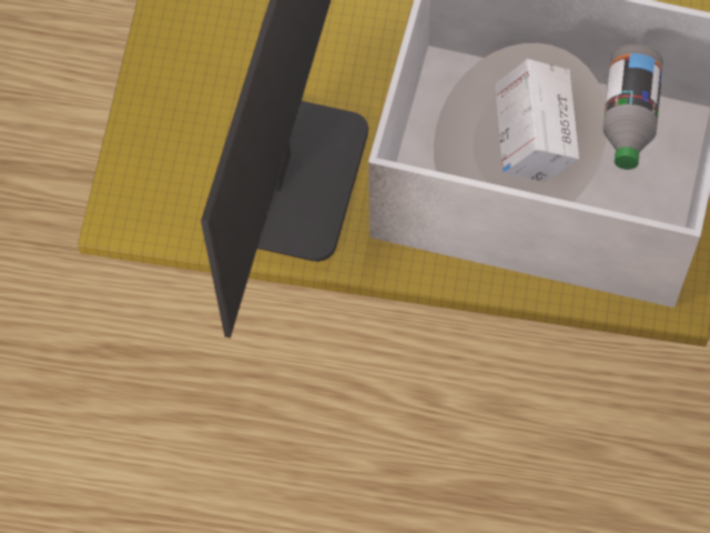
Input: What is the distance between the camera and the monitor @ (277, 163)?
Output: Approximately 2.42 metres.
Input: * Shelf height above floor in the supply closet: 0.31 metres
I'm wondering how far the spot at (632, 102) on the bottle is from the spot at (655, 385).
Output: I get 0.9 metres.
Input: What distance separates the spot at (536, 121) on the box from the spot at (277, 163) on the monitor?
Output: Somewhere around 0.32 metres.
